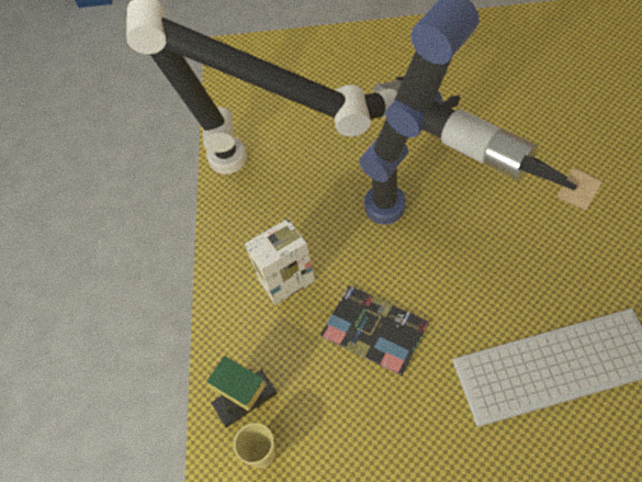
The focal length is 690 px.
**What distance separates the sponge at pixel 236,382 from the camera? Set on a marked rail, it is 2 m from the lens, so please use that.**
That's 2 m.

